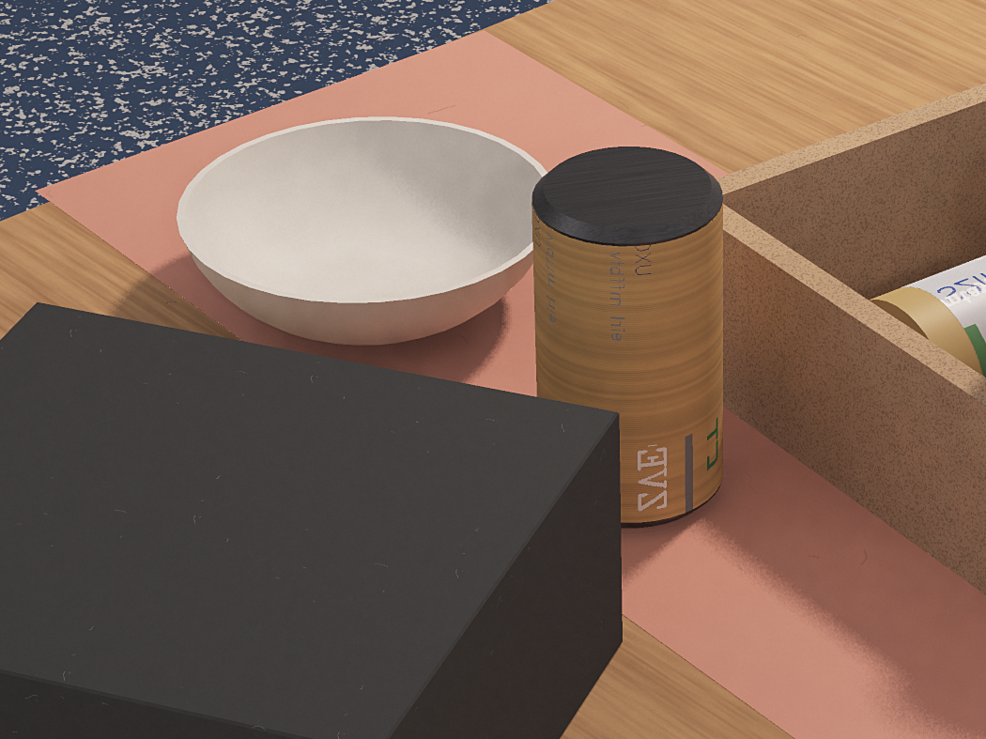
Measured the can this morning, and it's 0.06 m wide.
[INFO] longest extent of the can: 0.12 m
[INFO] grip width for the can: 0.06 m
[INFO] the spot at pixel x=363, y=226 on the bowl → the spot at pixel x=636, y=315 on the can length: 0.23 m
